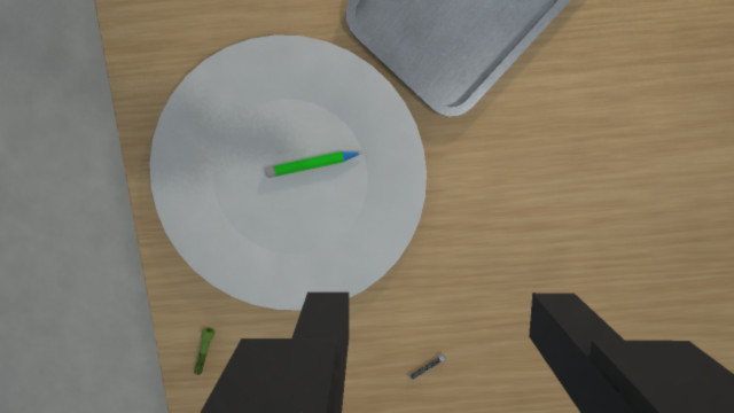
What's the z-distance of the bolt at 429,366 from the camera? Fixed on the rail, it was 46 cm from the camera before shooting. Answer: 46 cm
